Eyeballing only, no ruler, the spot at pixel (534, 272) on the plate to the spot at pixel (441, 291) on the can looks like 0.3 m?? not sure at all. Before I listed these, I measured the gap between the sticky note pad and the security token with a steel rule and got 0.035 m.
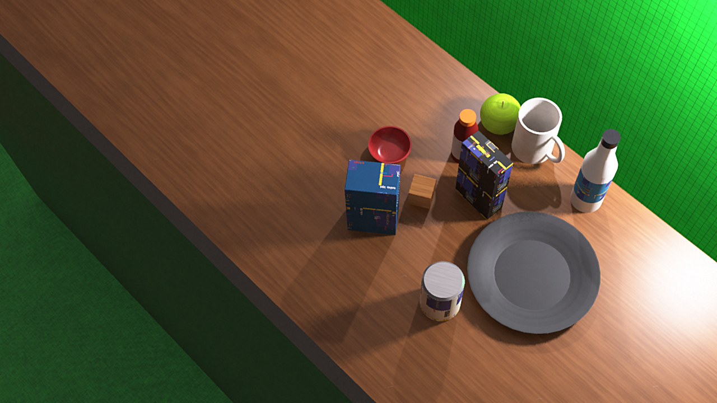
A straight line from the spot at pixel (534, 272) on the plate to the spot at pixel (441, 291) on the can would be 0.2 m long.
